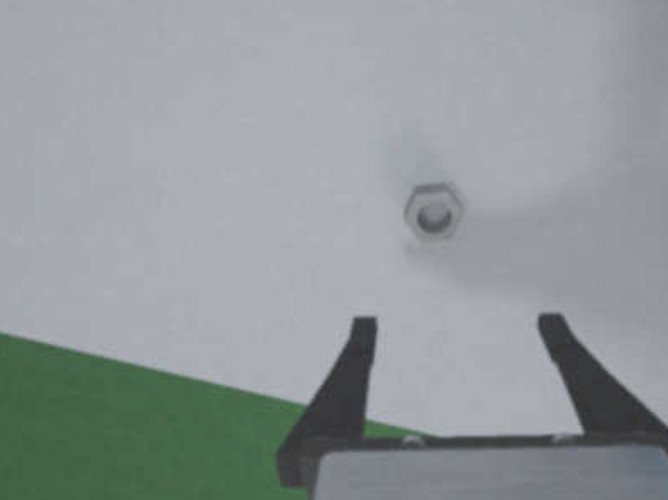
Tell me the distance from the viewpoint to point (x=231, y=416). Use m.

1.268 m.

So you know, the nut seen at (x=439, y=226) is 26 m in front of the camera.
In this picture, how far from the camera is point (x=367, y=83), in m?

0.191 m.

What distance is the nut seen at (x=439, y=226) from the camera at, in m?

About 0.211 m, going by the photo. Is 26 m a typo?

